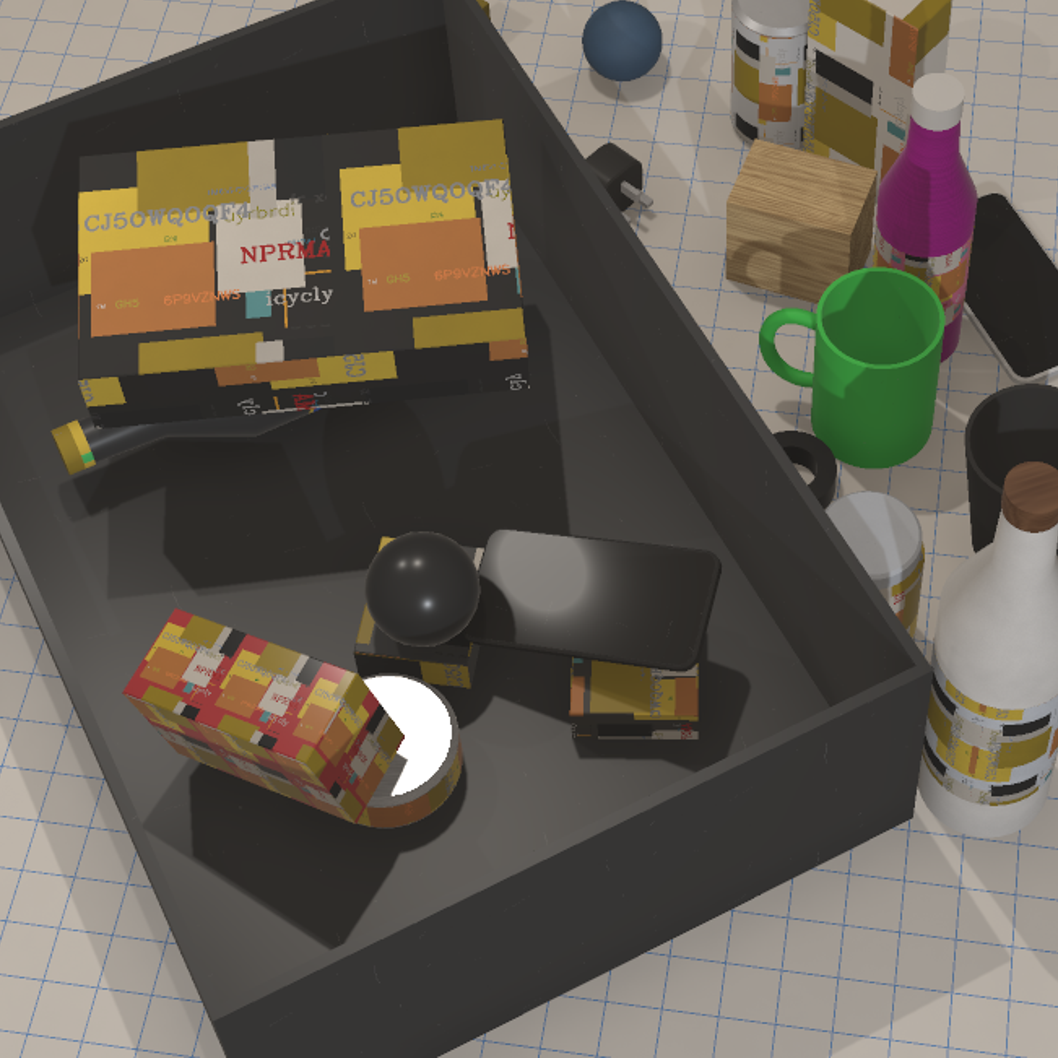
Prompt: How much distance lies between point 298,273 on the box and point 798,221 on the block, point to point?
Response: I'd say 1.1 ft.

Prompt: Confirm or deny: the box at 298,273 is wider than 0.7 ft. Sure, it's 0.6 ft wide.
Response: No

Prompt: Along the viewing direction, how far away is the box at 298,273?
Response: 5.3 ft.

